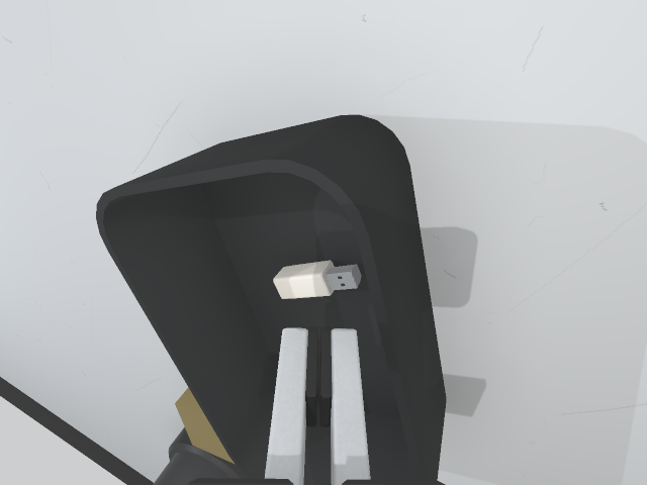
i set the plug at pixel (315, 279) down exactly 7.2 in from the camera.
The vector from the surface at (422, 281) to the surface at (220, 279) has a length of 4.8 in.
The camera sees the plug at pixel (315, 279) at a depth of 7.2 in.
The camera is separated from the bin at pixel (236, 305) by 8.9 in.
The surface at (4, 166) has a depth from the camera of 10.9 in.
